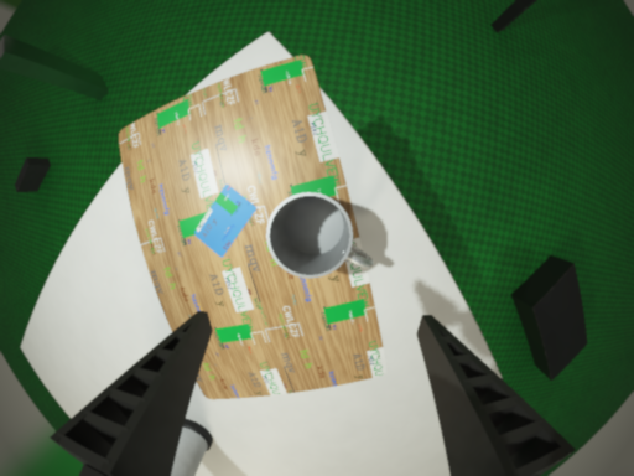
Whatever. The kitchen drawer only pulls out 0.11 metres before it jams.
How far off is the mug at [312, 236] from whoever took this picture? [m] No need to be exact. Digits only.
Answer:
0.34
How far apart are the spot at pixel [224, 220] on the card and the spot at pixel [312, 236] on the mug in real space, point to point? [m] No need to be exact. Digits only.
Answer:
0.12
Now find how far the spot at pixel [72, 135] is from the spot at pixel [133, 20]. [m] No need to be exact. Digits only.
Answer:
0.84
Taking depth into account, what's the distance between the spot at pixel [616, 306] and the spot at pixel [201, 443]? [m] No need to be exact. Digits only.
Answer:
2.84
